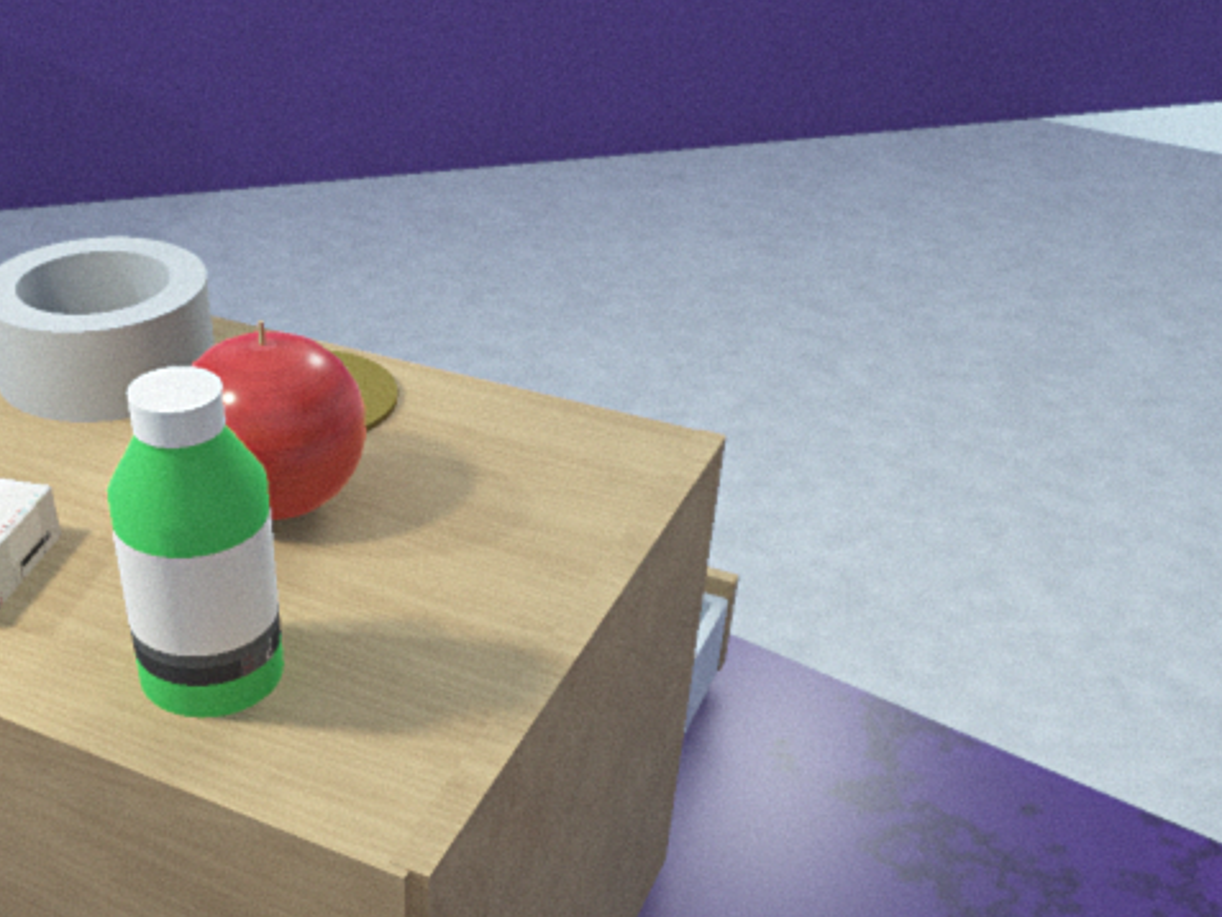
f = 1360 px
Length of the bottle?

~0.123 m.

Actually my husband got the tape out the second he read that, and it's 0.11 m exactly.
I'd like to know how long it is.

0.11 m.

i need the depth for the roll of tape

~0.567 m.

